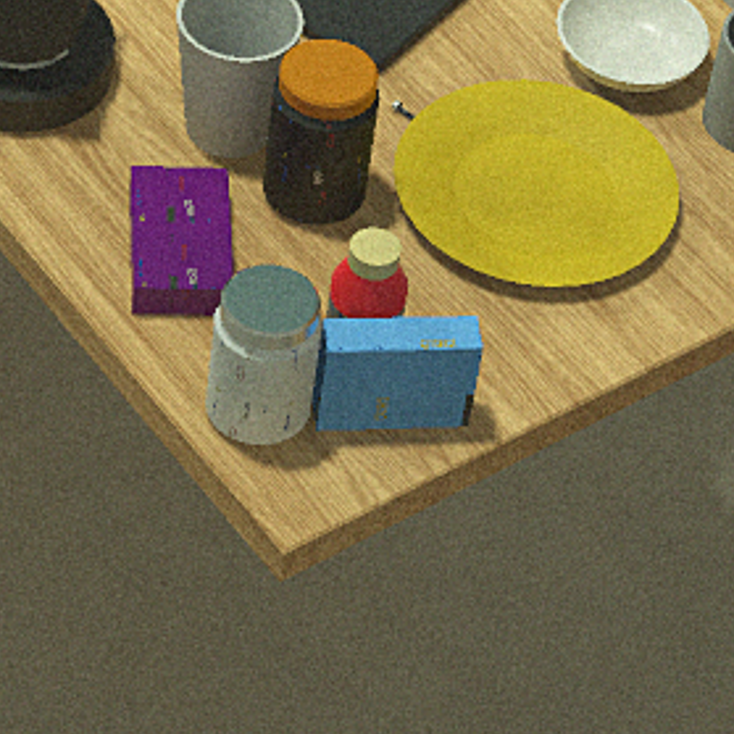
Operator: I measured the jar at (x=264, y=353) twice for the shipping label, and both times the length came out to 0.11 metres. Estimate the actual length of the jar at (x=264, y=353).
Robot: 0.11 metres.
